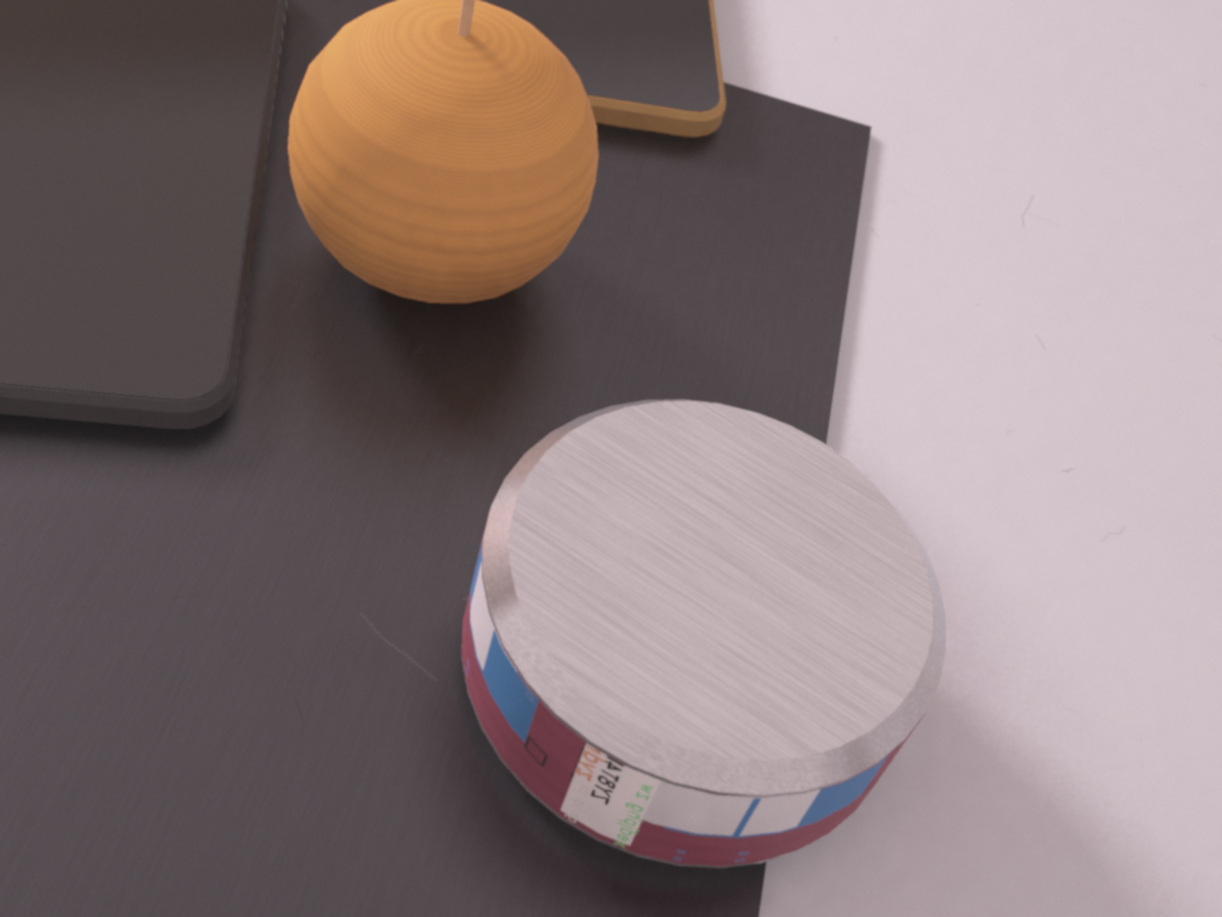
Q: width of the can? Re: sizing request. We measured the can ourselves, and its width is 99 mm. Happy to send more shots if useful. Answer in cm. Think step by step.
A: Actual size = 9.9 cm (as stated)
There's nothing to calculate: the width is 9.9 cm.
